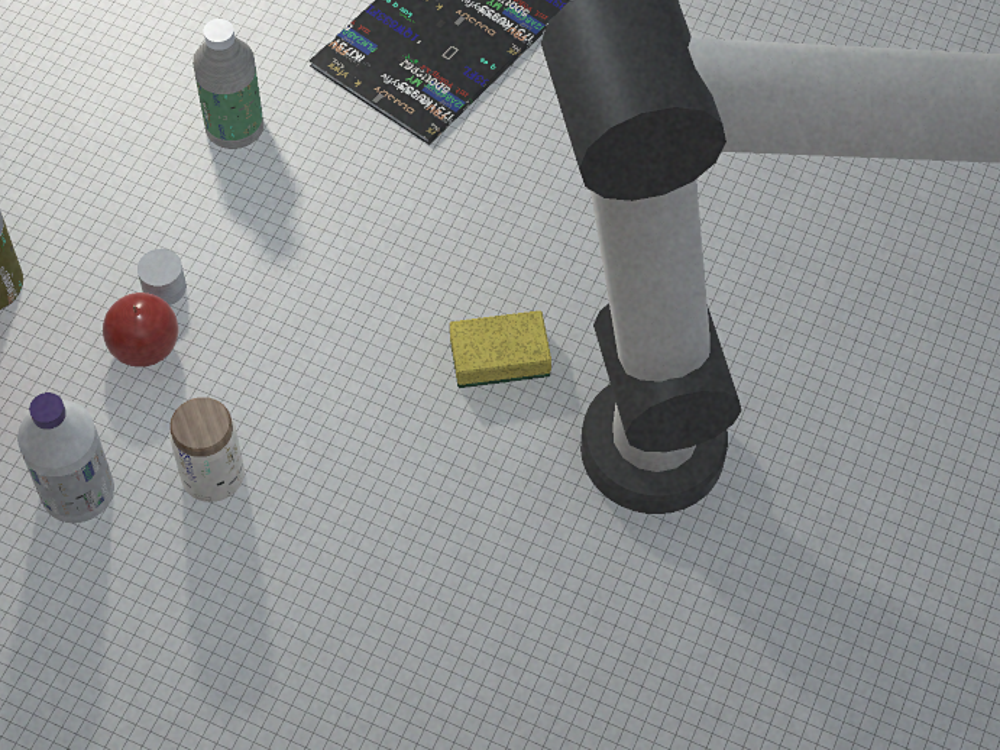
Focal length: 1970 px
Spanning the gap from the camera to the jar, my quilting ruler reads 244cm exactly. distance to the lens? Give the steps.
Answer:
Depth = 244.0 cm, as given
No estimate is needed, so the answer is 244.0 cm.
